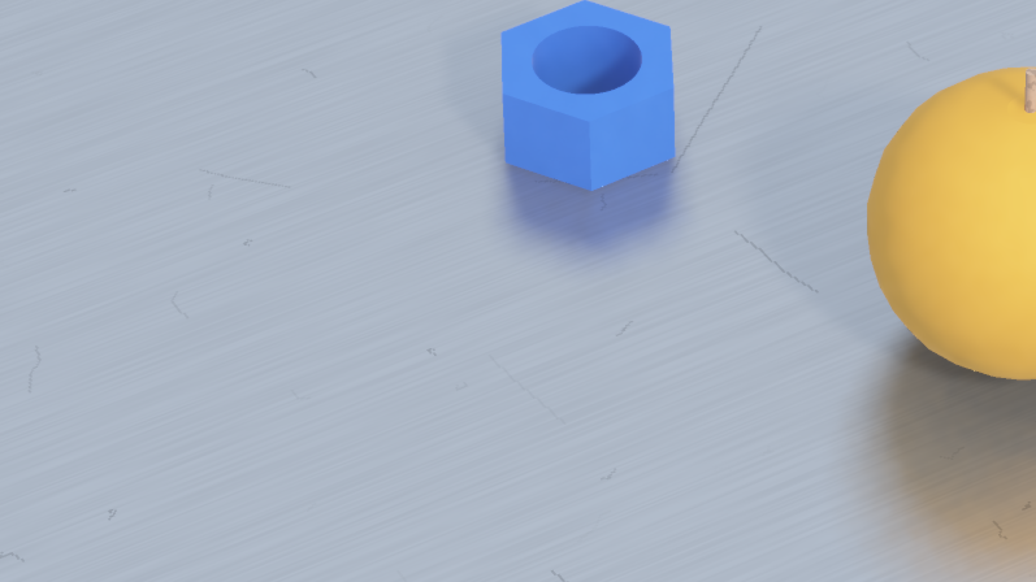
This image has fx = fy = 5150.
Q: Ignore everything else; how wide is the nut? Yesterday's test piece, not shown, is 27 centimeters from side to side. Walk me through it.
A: Depth ≈ 115.3 cm
Opposite edges: (502, 95), (673, 95)
Span in the image = 673 - 502 = 171 px
Real span = depth · span in the image / focal length = 115.3 · 171 / 5150 = 3.8 cm
